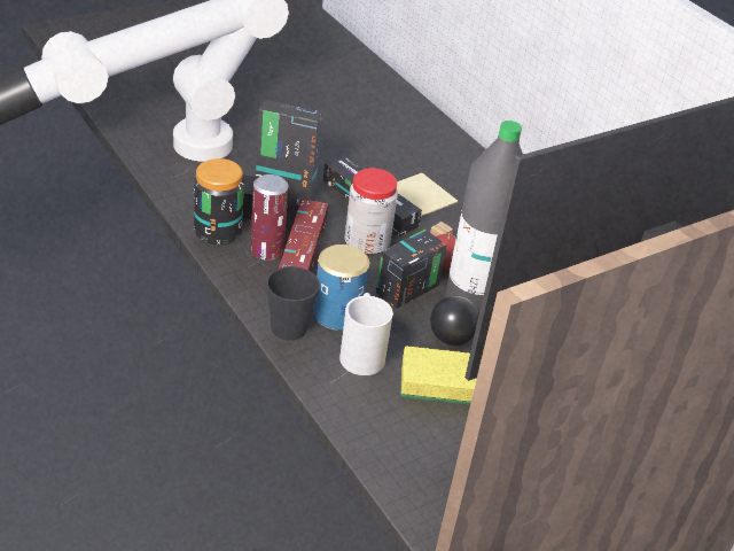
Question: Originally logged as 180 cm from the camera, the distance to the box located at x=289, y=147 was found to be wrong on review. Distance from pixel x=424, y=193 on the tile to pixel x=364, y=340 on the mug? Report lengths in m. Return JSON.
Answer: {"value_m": 0.48}

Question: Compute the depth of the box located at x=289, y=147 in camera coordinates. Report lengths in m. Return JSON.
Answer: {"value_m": 1.75}

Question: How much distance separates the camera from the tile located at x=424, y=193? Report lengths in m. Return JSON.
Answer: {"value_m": 1.89}

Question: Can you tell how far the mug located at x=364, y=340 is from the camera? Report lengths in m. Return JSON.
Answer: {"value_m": 1.49}

